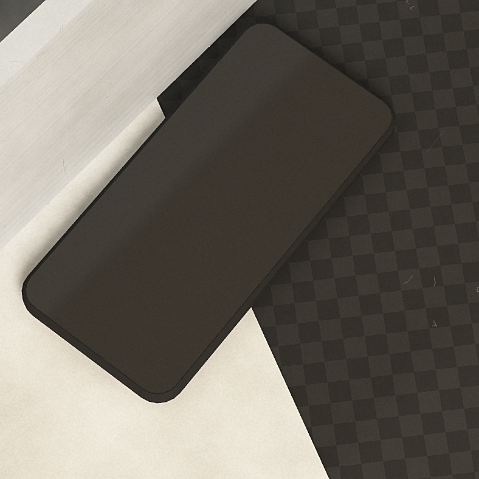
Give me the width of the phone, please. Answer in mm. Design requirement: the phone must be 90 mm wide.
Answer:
77 mm
